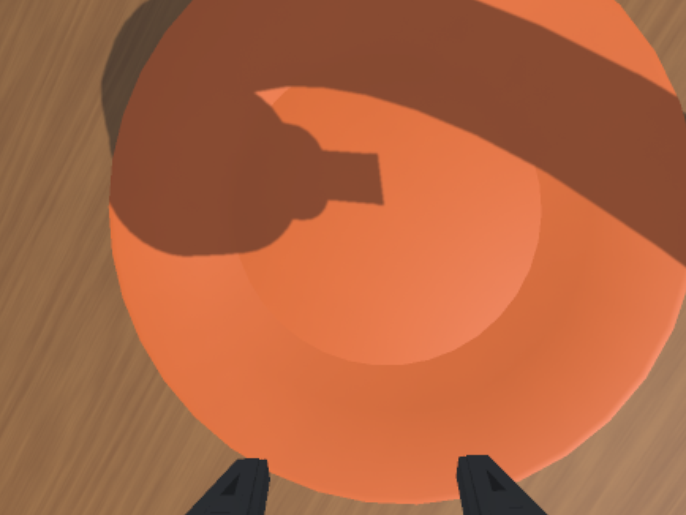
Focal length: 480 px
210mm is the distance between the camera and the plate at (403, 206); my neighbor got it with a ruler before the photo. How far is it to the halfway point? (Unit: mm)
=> 105mm
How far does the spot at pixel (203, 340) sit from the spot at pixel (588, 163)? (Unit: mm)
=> 183mm
